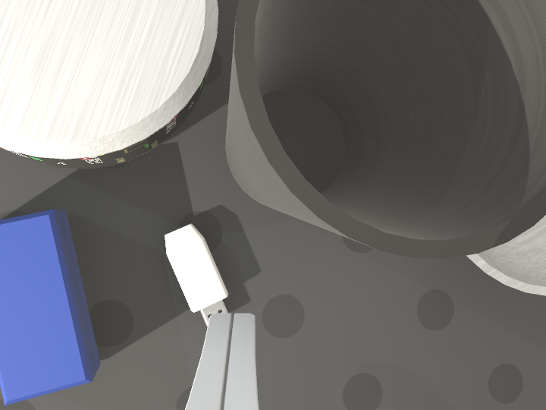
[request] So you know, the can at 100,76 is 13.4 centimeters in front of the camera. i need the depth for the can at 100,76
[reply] 13.4 centimeters
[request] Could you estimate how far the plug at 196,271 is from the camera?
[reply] Approx. 16.5 centimeters
